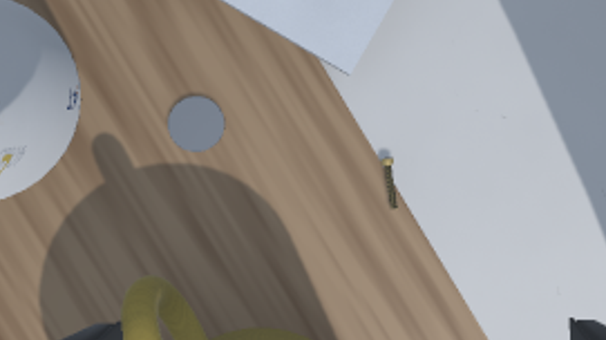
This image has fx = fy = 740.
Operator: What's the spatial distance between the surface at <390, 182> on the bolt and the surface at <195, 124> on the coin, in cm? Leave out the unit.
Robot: 7.5
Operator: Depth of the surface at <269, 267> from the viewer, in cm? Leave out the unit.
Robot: 28.1
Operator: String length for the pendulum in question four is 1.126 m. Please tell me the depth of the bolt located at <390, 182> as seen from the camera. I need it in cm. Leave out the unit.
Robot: 27.5
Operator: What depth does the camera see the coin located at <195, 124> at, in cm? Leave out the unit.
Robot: 27.4
